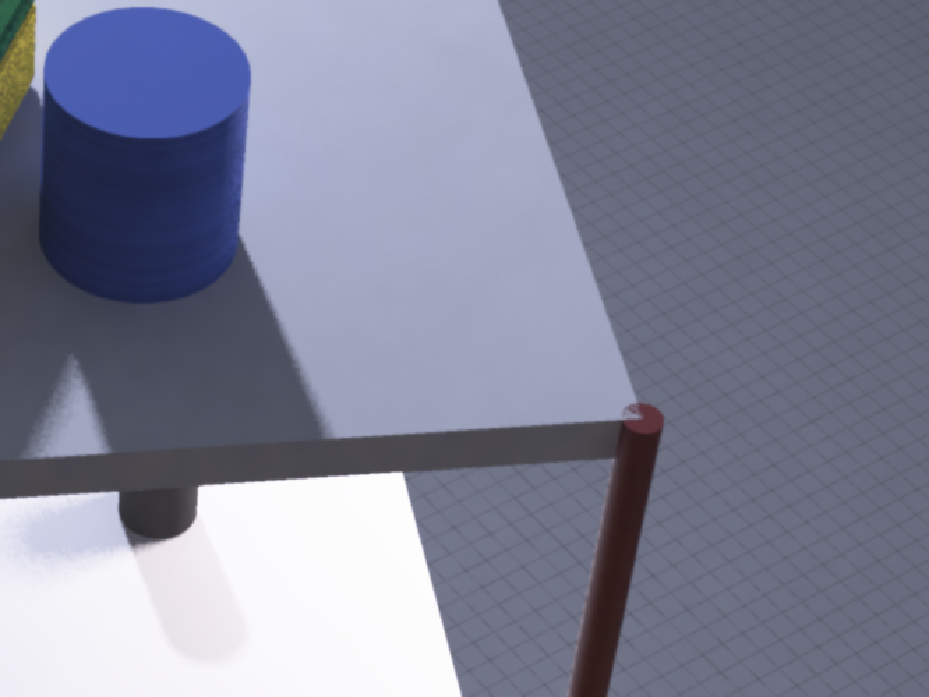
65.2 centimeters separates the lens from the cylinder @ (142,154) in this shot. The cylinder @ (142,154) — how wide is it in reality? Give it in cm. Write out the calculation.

Distance ≈ 65.2 cm, as given
Opposite edges: (42, 151), (242, 158)
Apparent size = √((242 - 42)² + (158 - 151)²) = 200 px
Focal length ≈ 3260 px
Actual size = distance · apparent size / focal length = 65.2 · 200 / 3260 = 4.0 cm
